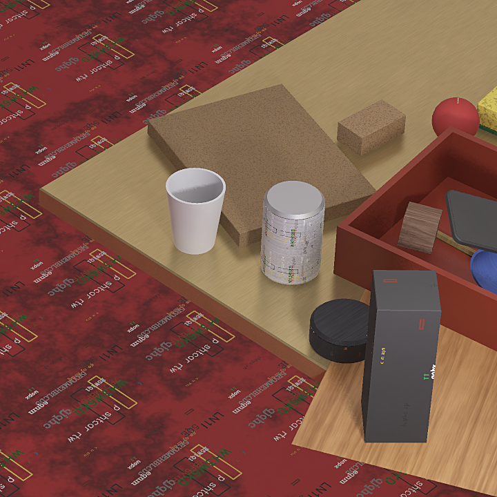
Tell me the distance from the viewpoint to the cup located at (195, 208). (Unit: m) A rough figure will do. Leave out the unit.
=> 3.1
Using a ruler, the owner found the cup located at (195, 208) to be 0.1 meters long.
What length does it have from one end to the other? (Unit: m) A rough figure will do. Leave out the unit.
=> 0.1
